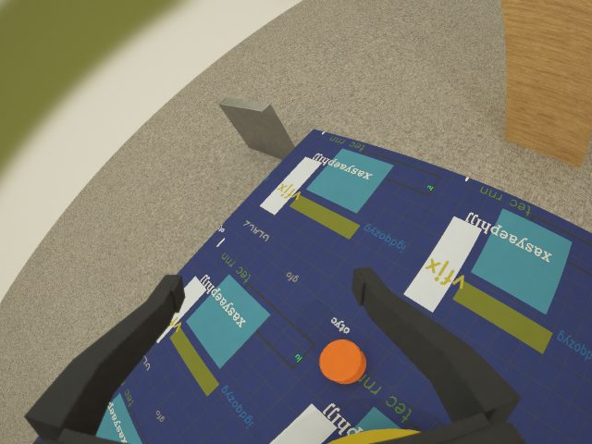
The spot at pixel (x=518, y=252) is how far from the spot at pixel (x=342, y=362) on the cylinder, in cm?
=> 24.7
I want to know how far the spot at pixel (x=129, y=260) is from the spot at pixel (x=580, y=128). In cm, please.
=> 284.6
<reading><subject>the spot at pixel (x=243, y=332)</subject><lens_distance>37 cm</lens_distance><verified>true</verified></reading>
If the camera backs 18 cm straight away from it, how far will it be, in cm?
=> 55
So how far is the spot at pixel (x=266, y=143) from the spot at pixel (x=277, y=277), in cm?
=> 149.3
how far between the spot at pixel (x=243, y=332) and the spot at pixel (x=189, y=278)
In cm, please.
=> 15
